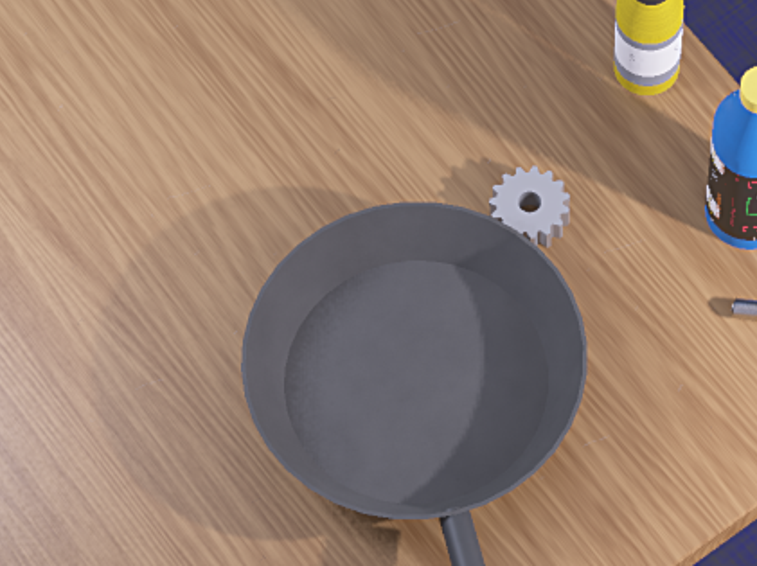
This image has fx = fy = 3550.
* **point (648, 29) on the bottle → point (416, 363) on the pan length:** 0.29 metres.
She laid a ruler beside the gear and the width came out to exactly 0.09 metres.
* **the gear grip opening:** 0.09 metres.
